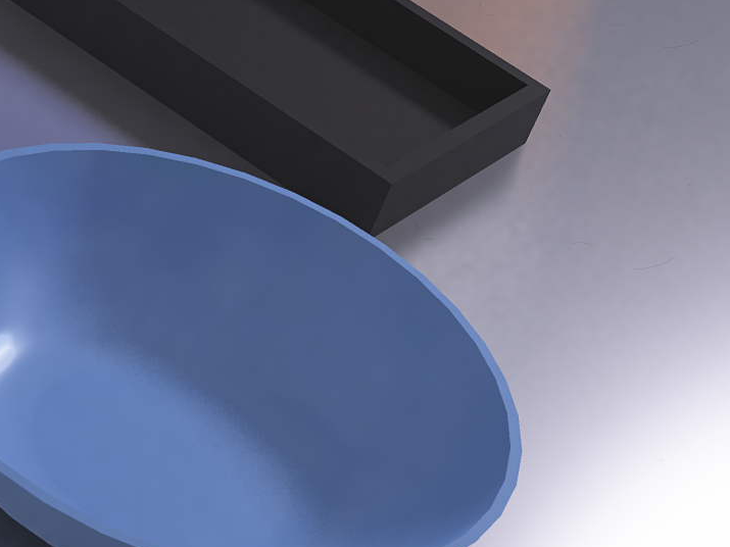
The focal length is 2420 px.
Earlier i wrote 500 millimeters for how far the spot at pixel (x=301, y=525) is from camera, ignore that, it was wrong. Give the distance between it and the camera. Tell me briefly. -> It's about 595 millimeters away.
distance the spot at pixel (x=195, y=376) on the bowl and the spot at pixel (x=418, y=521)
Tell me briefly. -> My estimate is 78 millimeters.
